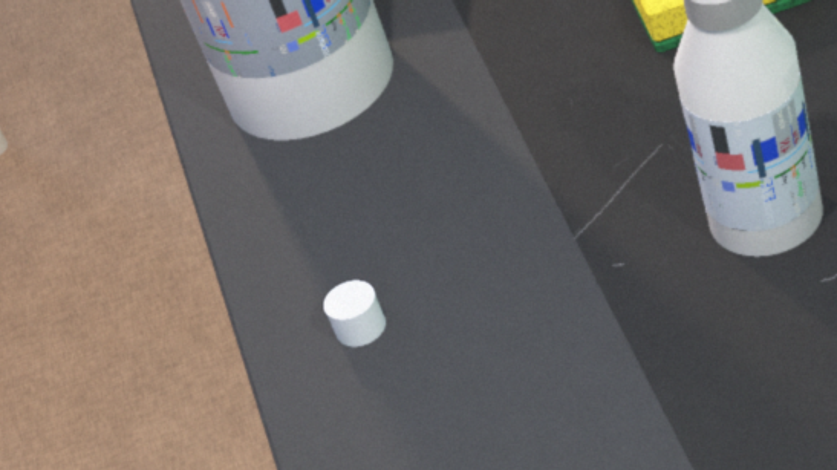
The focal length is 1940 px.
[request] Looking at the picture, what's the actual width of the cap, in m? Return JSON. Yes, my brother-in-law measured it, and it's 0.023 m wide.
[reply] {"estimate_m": 0.023}
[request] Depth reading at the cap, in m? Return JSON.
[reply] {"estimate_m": 0.854}
